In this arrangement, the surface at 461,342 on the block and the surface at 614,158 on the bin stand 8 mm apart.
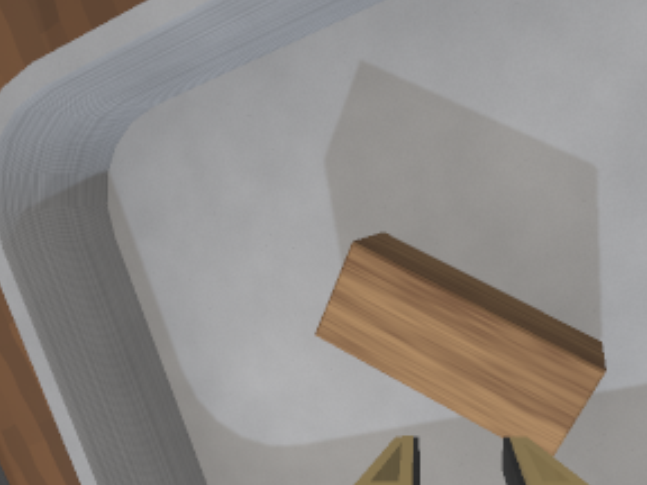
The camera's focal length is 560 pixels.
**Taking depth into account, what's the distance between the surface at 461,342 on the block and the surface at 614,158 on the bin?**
Roughly 8 cm. The 8 mm figure must have the wrong number or unit.

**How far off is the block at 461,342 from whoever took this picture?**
16 cm

